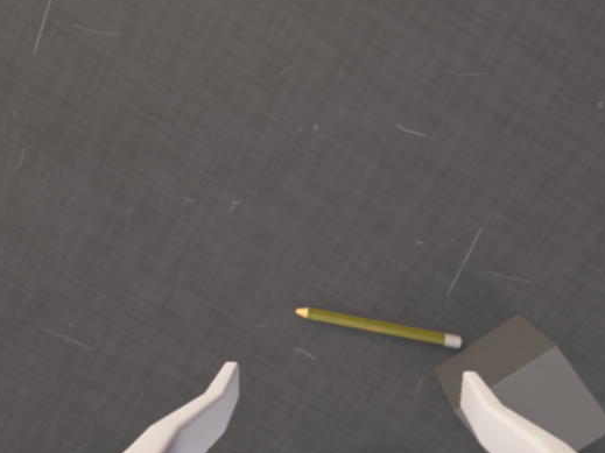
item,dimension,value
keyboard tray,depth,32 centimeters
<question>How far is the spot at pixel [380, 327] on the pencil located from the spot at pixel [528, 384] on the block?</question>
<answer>About 7.7 centimeters, straight-line.</answer>
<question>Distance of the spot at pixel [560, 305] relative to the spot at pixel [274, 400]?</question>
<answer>Looks like 17.8 centimeters.</answer>
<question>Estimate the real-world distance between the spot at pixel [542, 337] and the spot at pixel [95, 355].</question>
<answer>approx 25.7 centimeters</answer>
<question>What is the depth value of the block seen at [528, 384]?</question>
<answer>Depth: 18.1 centimeters.</answer>
